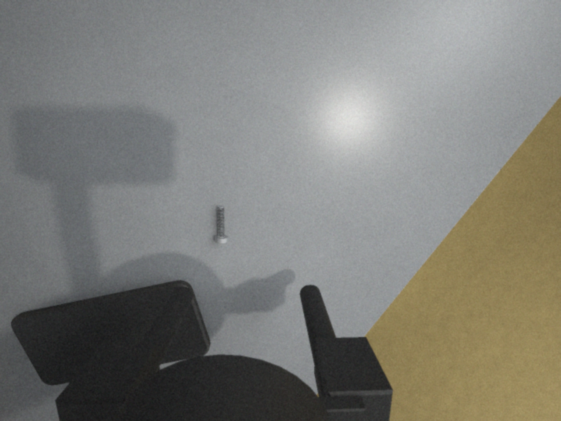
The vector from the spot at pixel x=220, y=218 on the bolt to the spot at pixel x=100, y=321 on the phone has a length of 13.1 cm.
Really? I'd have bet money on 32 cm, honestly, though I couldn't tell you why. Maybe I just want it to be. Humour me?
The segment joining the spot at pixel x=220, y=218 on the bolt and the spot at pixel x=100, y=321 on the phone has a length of 13.1 cm.
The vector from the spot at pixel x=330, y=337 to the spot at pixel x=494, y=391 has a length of 201.4 cm.
